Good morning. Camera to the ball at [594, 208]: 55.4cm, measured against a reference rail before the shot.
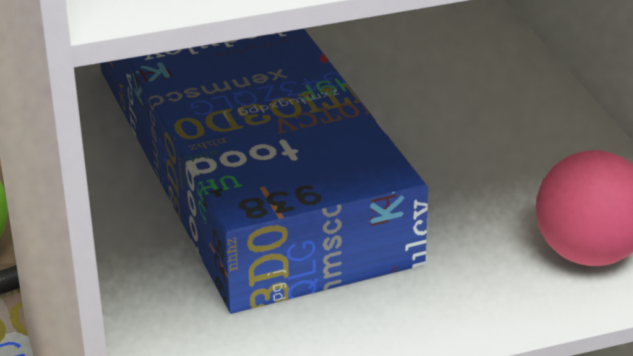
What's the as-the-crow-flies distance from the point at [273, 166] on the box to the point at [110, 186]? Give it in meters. 0.088 meters.
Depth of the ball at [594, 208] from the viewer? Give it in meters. 0.554 meters.
